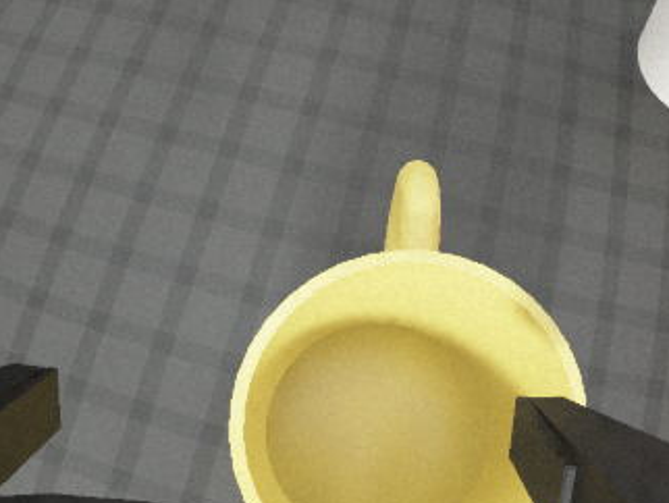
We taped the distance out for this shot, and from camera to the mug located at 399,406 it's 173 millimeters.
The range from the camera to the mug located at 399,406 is 173 millimeters.
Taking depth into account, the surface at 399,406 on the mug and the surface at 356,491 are 25 millimeters apart.
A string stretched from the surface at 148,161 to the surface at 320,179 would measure 52 millimeters.
